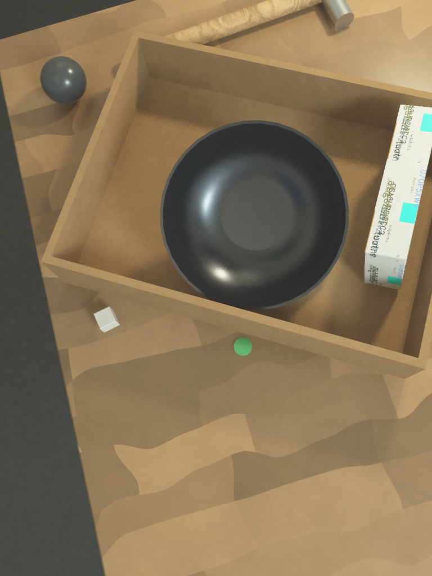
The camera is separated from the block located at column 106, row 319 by 613 mm.
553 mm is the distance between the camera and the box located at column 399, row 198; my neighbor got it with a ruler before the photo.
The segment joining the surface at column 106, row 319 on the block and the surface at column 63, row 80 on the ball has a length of 301 mm.
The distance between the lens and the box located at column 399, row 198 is 553 mm.
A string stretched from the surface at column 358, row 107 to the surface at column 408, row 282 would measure 216 mm.
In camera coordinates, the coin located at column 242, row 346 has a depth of 617 mm.
